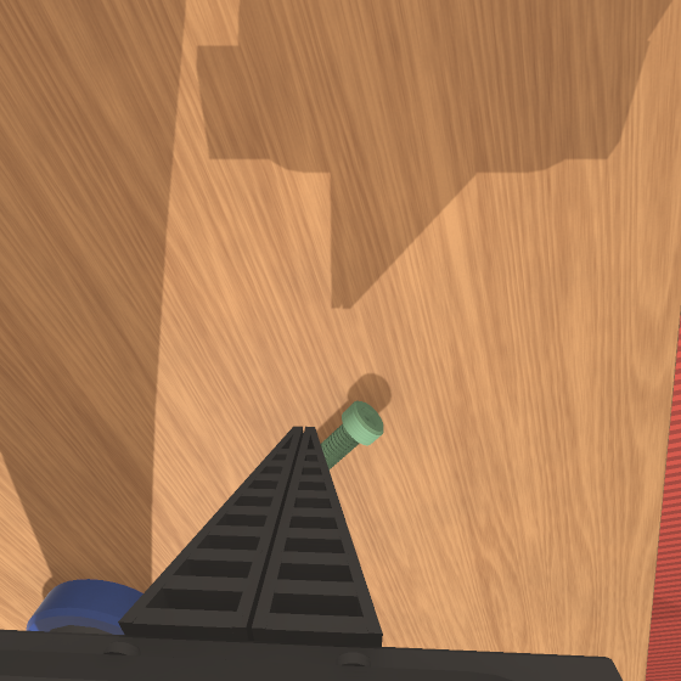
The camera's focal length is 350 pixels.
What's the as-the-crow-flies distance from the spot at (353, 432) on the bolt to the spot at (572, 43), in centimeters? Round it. 15
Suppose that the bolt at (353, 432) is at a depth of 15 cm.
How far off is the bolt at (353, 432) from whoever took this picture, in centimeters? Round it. 15
